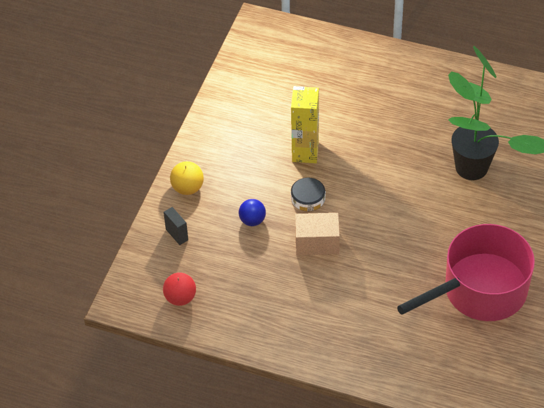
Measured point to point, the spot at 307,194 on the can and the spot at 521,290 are 0.59 meters apart.
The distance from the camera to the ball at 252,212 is 3.73 meters.
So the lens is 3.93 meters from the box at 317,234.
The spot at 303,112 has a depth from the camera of 4.01 meters.
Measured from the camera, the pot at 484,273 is 3.93 meters away.
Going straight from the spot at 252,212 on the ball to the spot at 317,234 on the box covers 0.19 meters.
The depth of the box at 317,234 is 3.93 meters.
